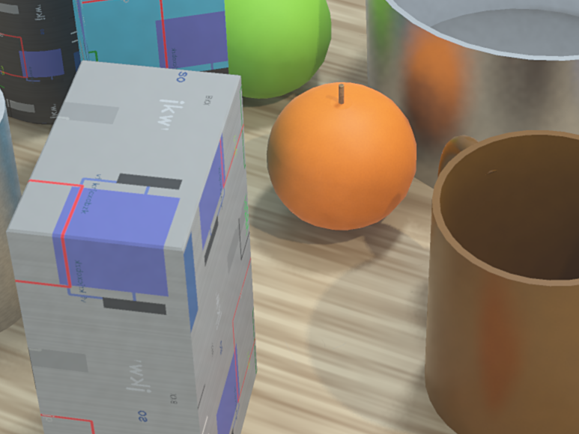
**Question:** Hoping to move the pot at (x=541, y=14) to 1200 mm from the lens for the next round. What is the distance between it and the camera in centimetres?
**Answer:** 93.4 cm

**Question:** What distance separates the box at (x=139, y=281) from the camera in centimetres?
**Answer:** 58.5 cm

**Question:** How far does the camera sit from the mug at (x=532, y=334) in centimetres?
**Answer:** 66.1 cm

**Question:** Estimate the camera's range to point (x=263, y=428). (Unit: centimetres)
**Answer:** 72.9 cm

